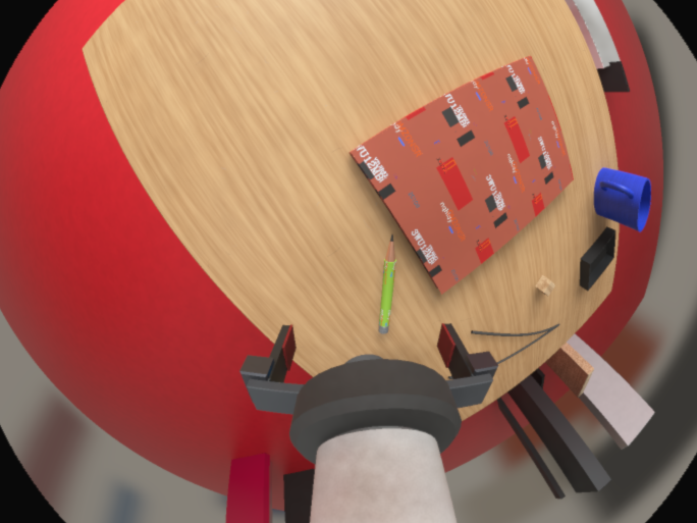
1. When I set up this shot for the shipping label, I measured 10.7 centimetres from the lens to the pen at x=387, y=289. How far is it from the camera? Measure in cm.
10.7
